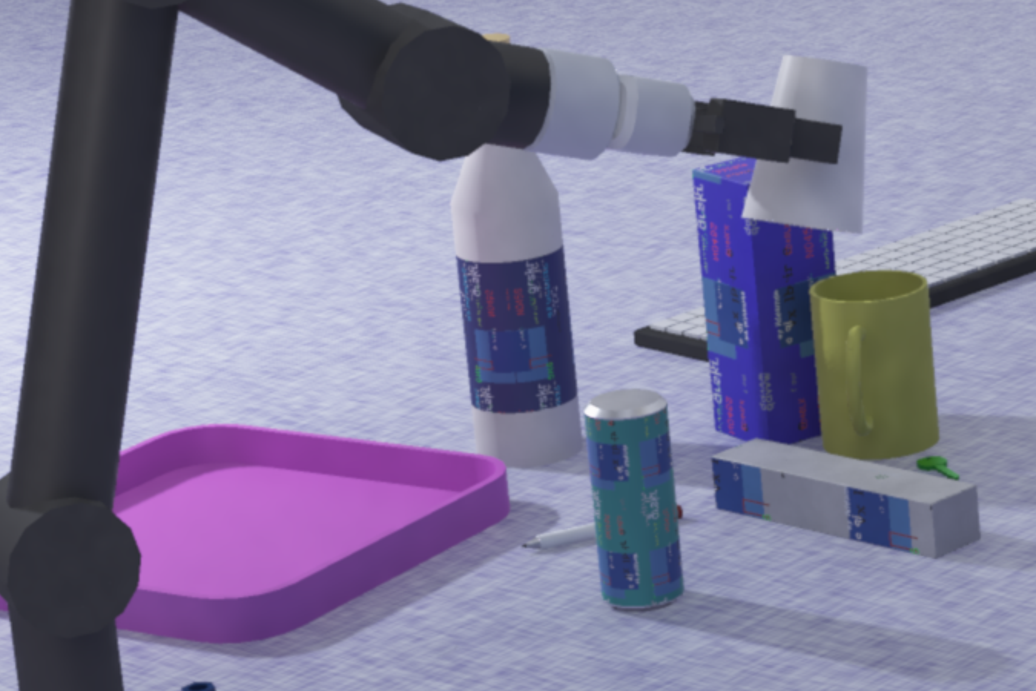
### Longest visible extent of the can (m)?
0.14 metres

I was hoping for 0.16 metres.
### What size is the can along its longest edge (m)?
0.14 metres

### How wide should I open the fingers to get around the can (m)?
0.05 metres

